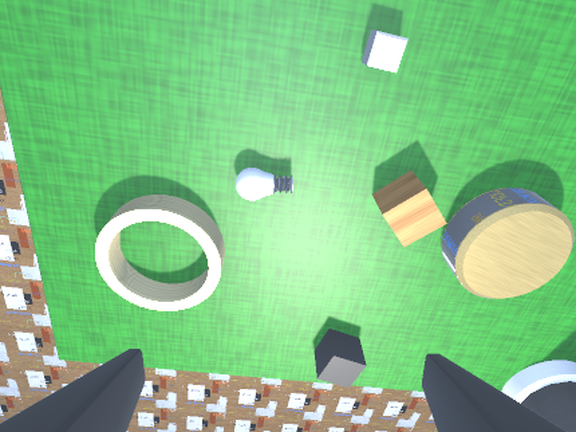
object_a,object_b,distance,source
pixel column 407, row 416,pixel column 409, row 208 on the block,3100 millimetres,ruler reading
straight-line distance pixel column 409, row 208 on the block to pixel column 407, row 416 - 3100 millimetres
